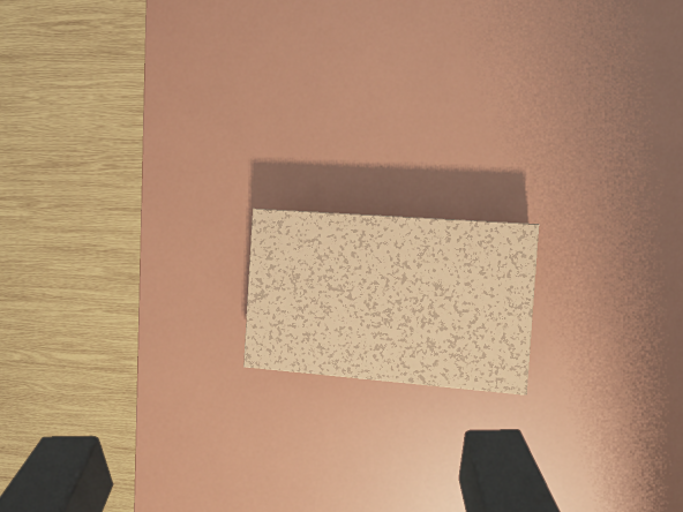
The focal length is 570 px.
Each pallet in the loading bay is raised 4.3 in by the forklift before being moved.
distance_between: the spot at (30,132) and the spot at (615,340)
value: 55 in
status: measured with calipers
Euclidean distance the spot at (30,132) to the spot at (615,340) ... 55 in
